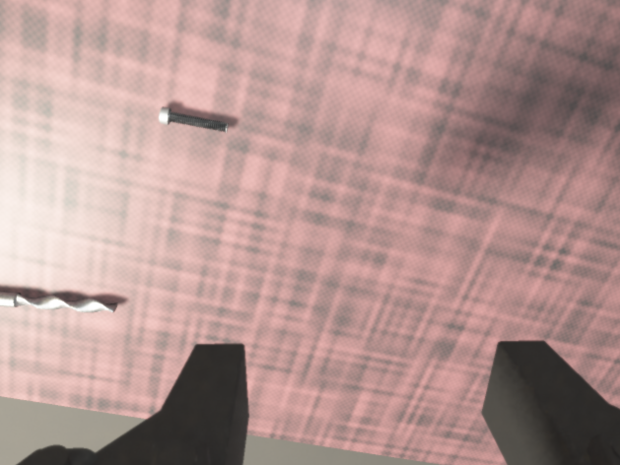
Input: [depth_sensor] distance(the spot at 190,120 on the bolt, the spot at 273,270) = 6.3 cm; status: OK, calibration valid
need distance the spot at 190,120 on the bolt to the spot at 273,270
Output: 6.3 cm
